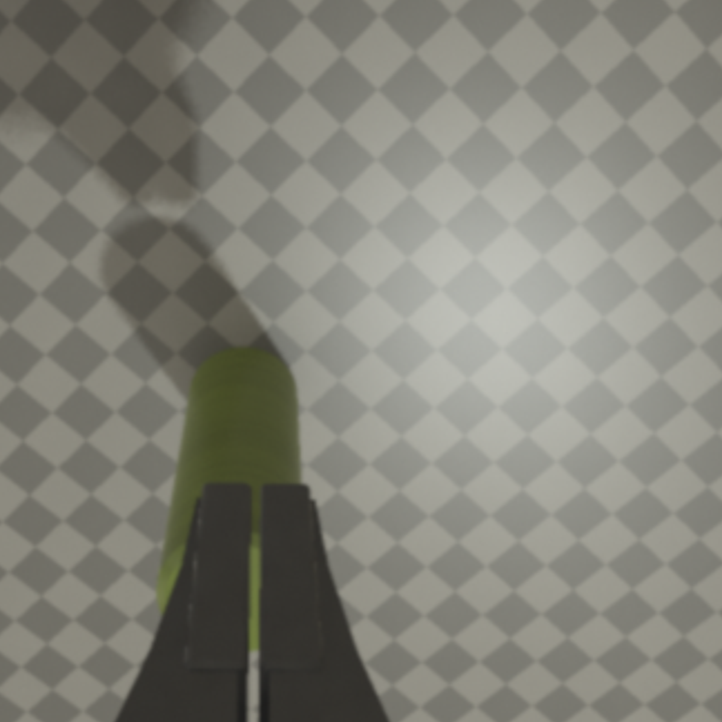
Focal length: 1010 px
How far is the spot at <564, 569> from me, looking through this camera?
0.21 meters
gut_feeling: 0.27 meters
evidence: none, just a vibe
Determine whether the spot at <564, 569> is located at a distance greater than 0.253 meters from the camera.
No
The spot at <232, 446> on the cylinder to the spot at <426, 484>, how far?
0.059 meters
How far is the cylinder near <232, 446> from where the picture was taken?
0.15 meters
